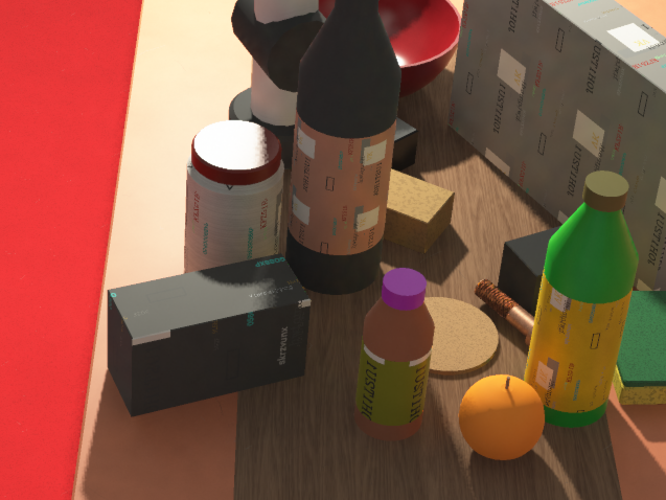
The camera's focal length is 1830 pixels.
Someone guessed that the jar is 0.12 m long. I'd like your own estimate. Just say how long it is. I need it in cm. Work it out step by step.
Depth ≈ 138.9 cm
Opposite edges: (232, 263), (236, 121)
Span in pixels = sqrt((236 - 232)^2 + (263 - 121)^2) = 142 px
Actual span = depth * span in pixels / focal length = 138.9 * 142 / 1830 = 10.8 cm
